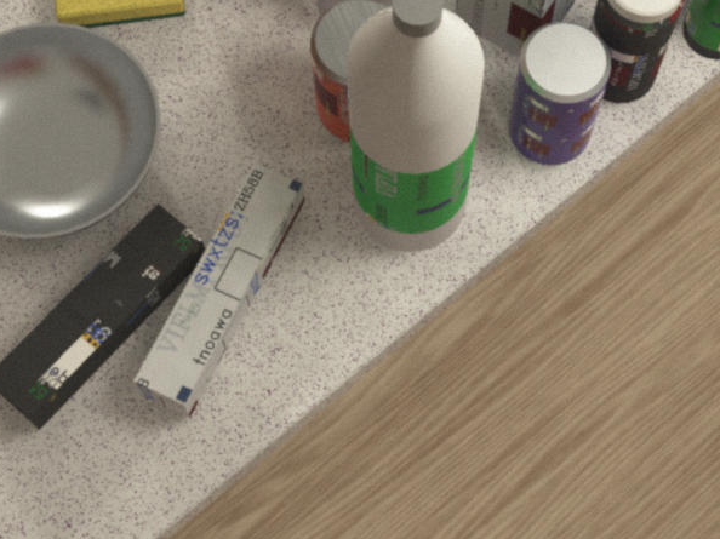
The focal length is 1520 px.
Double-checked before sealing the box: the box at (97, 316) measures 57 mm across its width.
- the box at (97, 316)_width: 57 mm
